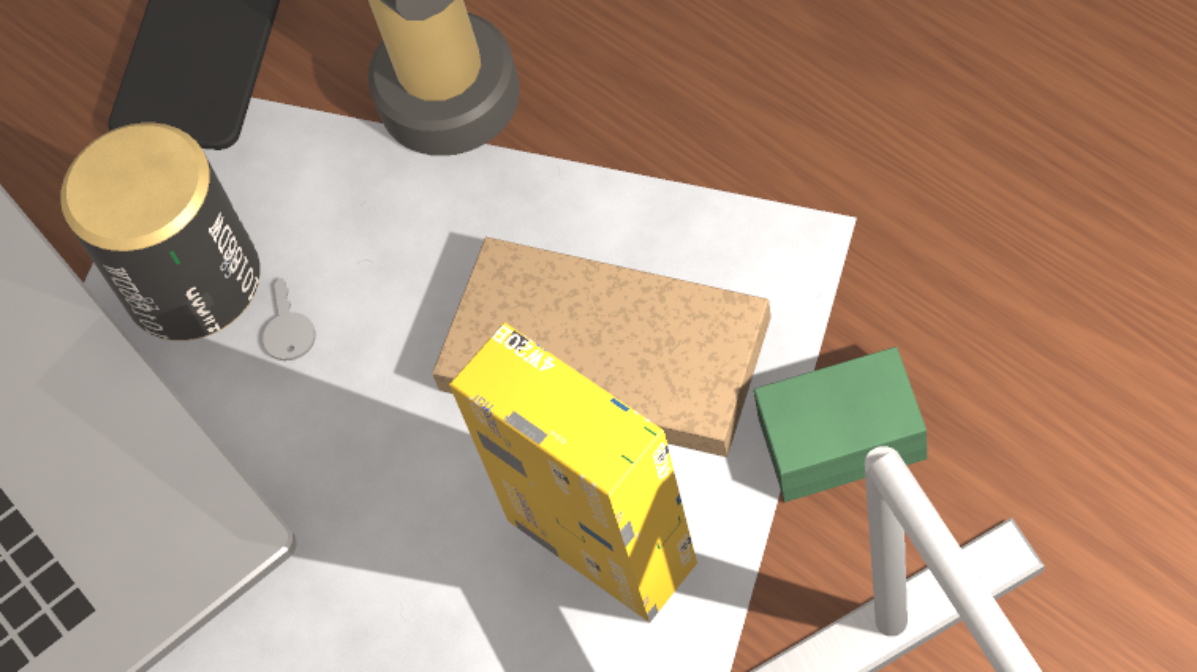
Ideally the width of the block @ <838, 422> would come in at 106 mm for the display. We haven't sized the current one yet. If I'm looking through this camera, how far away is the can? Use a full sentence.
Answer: The range from the camera to the can is 1130 mm.
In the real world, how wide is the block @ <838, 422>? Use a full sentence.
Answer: Edge to edge, the block @ <838, 422> spans 78 mm.
